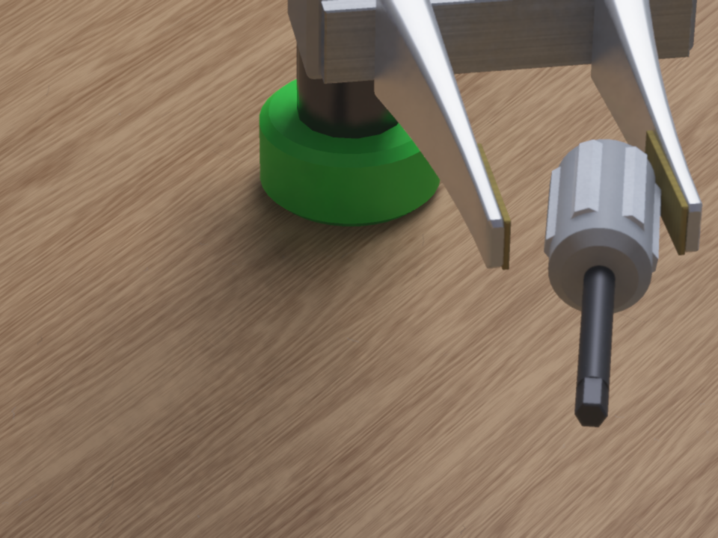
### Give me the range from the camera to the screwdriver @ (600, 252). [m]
Close to 0.771 metres.

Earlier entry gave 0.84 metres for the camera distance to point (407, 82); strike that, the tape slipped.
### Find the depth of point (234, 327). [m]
About 1.306 metres.

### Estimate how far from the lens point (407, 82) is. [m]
0.845 metres or so.

